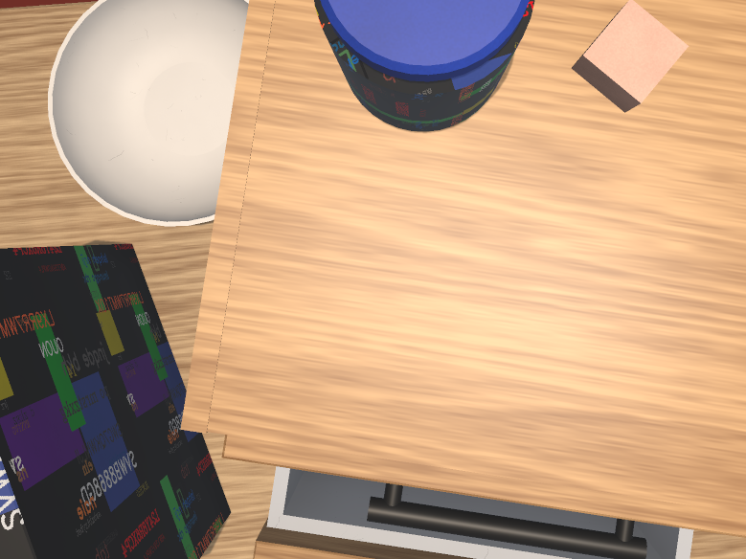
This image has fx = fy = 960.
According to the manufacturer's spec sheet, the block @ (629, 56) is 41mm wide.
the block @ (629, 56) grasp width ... 41mm
